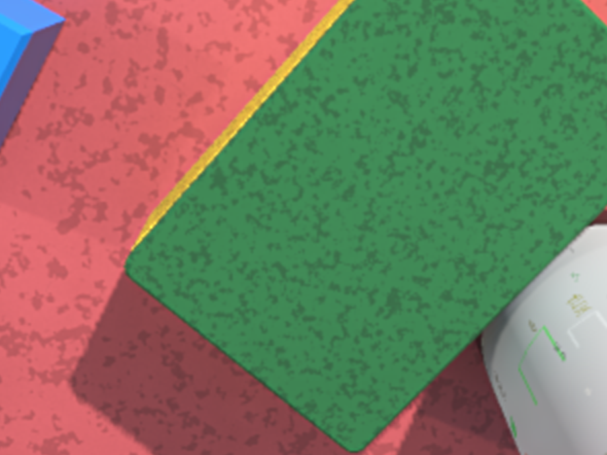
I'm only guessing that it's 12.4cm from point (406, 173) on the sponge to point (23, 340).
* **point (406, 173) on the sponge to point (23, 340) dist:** 10.7cm
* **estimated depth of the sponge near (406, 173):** 19.3cm
